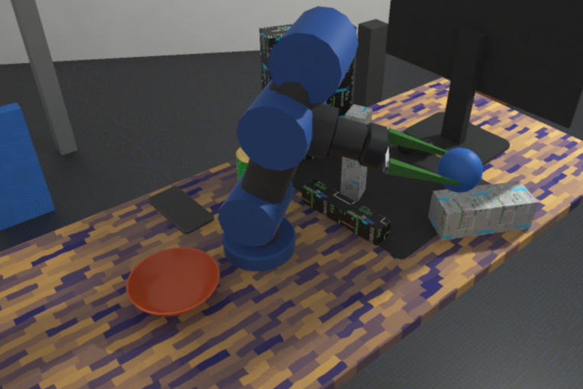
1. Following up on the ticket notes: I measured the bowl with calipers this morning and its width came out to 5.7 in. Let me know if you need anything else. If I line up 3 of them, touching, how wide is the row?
17.1 in.
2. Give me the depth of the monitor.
43.9 in.
